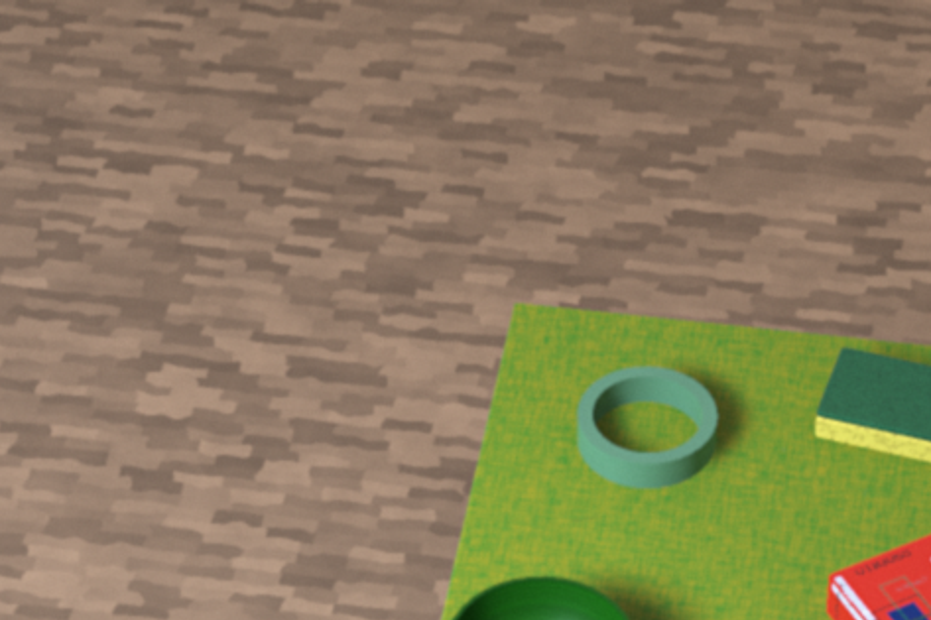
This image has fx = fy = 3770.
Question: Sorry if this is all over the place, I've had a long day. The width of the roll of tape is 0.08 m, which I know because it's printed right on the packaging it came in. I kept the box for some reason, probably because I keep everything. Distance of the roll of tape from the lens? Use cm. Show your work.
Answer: Real size = 8.0 cm (your figure)
Edge pixels: (577, 427), (715, 427)
Size in the image = 715 - 577 = 138 px
Depth = focal length · real size / size in the image = 3770 · 8.0 / 138 = 218.6 cm
